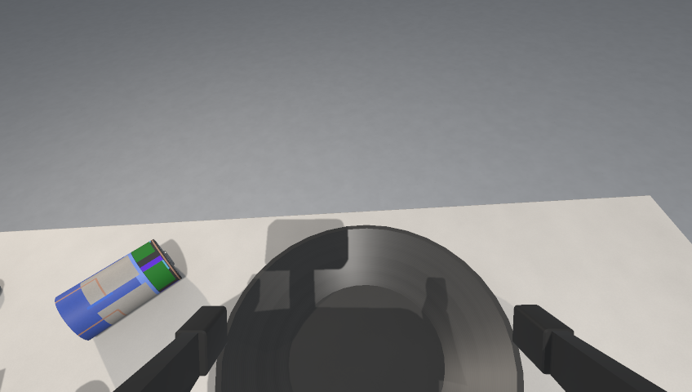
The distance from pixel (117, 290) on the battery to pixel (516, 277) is 0.25 m.
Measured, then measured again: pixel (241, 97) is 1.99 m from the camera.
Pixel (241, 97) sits 1.99 m from the camera.
